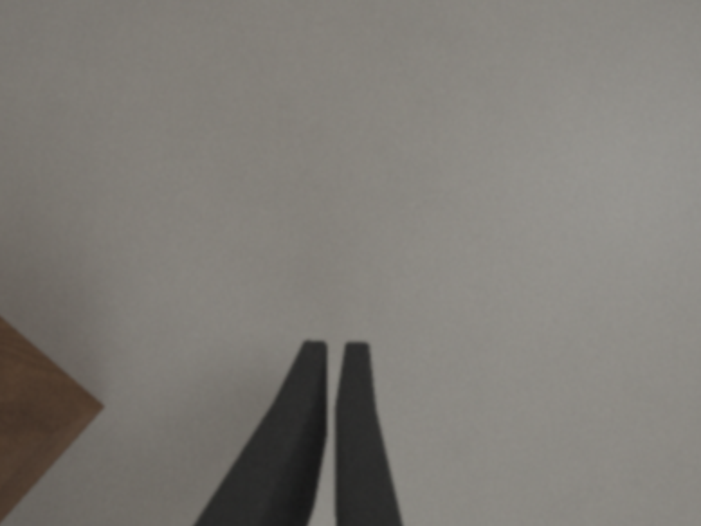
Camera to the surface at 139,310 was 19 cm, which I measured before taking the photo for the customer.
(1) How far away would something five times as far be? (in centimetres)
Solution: 95 cm
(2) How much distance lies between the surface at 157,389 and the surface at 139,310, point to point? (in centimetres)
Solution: 2.5 cm
